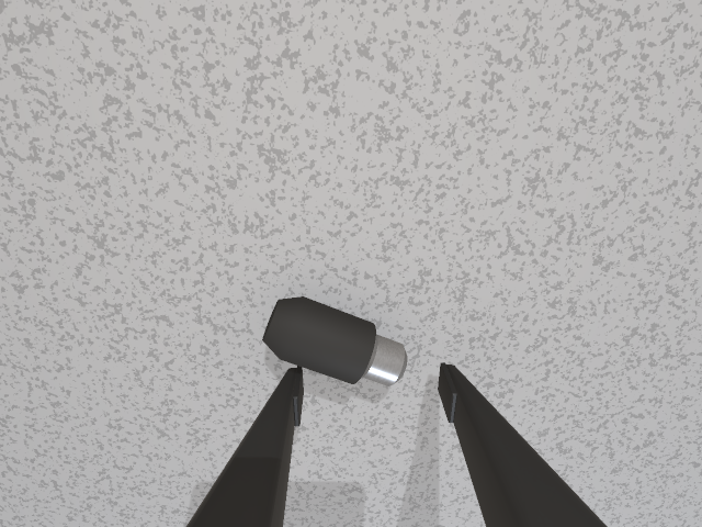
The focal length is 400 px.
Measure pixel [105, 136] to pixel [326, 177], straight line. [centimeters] 6.2
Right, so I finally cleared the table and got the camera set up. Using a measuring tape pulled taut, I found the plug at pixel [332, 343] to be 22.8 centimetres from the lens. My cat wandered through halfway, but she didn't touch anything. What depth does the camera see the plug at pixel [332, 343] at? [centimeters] 22.8
